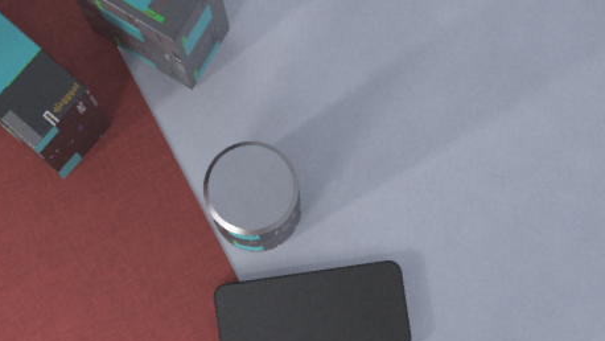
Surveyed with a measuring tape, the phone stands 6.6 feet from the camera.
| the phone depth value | 6.6 feet. |
